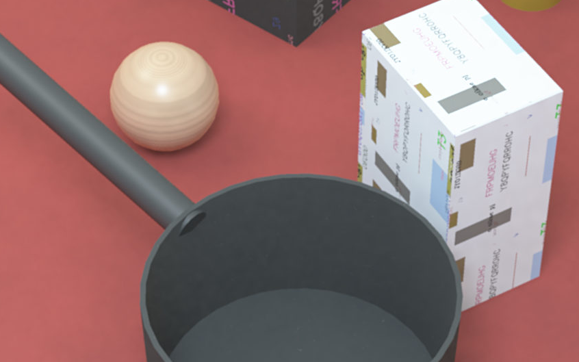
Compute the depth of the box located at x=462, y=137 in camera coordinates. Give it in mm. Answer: 1130 millimetres
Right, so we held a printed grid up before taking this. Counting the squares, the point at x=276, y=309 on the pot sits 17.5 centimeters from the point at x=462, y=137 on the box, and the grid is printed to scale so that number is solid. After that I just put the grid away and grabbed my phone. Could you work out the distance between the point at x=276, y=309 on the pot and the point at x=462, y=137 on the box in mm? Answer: 175 millimetres
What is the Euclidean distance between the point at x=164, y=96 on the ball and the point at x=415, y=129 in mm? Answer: 185 millimetres
